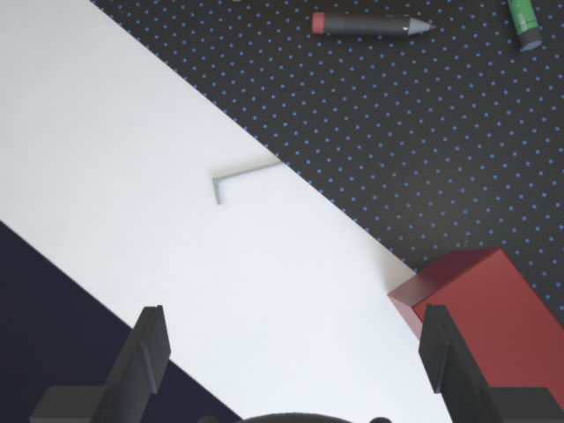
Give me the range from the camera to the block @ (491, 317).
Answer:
8.6 inches
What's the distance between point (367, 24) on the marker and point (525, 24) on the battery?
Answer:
4.8 inches
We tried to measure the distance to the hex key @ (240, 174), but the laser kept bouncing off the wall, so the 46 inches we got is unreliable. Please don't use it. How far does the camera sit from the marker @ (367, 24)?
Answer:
12.9 inches
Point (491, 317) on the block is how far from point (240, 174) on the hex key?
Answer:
8.2 inches
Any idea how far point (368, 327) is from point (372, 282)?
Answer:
1.4 inches
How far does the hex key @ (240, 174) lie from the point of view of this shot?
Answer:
13.2 inches
